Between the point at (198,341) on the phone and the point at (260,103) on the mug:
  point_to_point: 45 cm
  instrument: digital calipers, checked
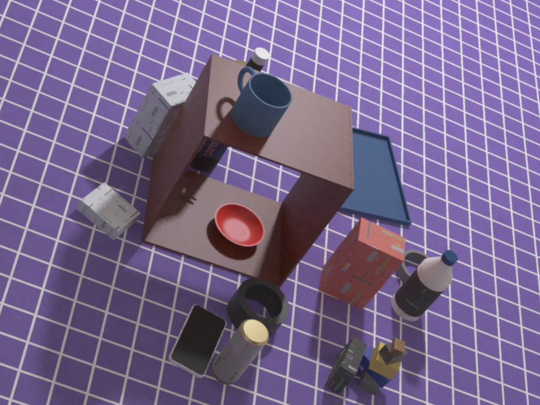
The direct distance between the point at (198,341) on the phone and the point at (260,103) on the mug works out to 45 cm.
